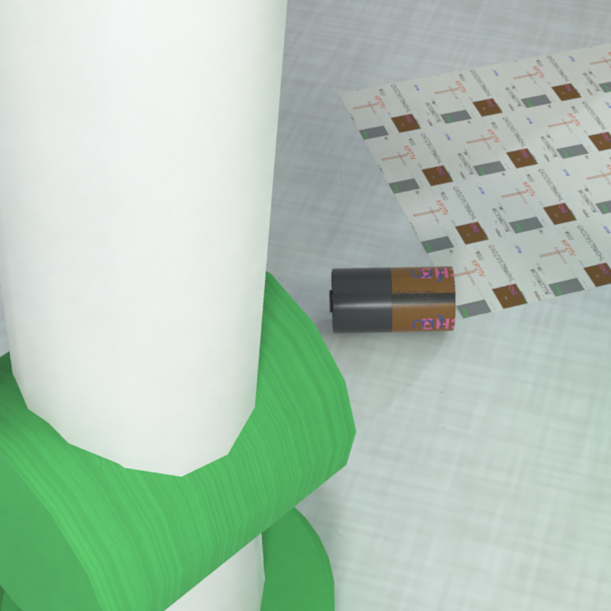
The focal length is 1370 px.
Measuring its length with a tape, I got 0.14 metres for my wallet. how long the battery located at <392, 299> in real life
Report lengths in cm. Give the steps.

Distance ≈ 67.6 cm
Endpoints: (329, 301), (454, 298)
Span in the image = sqrt((454 - 329)^2 + (301 - 298)^2) = 125 px
Physical span = distance * span in the image / focal length = 67.6 * 125 / 1370 = 6.2 cm
